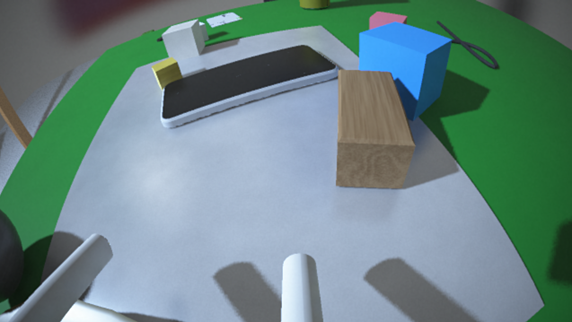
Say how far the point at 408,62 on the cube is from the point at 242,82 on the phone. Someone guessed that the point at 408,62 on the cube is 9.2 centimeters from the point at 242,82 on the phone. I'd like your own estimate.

about 12.2 centimeters

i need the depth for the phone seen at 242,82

about 19.6 centimeters

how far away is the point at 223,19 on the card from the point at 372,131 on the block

about 42.3 centimeters

